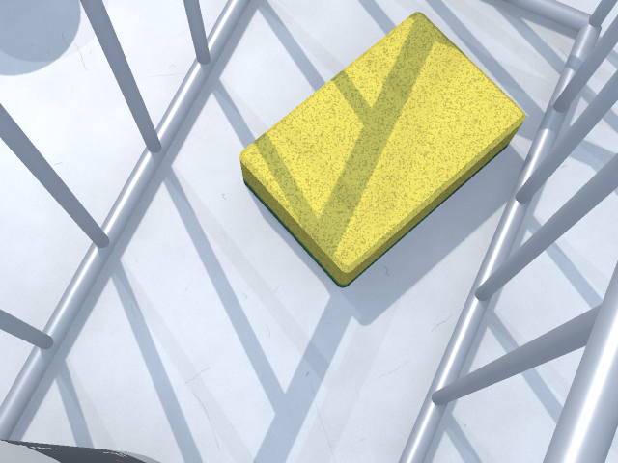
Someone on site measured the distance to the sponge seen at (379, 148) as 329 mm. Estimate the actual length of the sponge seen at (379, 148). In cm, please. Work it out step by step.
Depth = 32.9 cm (your figure)
Opposite edges: (285, 227), (473, 62)
Size in the image = √((473 - 285)² + (227 - 62)²) = 250 px
Focal length ≈ 830 px
Actual size = depth × size in the image / focal length = 32.9 × 250 / 830 = 9.9 cm
